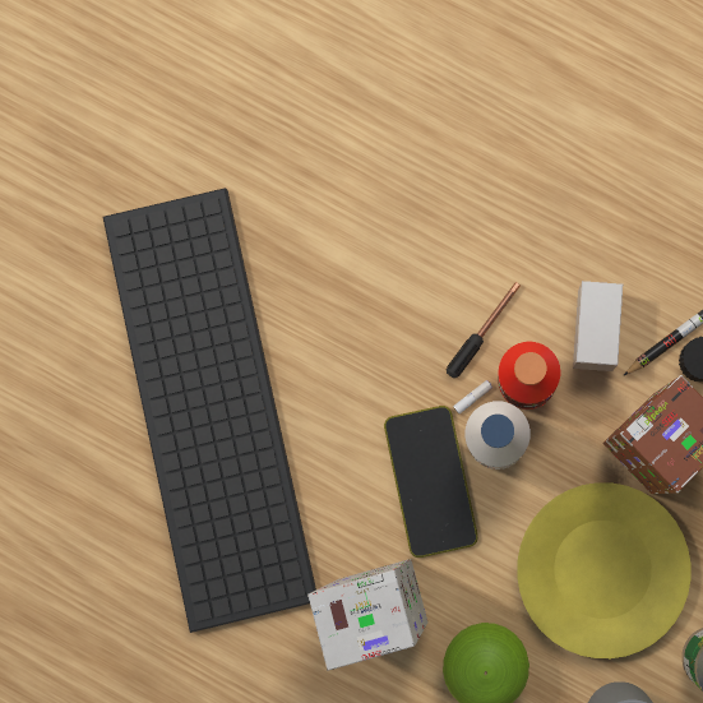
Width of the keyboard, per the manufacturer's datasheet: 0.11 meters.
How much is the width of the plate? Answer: 0.15 meters wide.
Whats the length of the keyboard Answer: 0.37 meters.
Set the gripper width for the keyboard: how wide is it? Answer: I'll go with the given 0.11 meters.
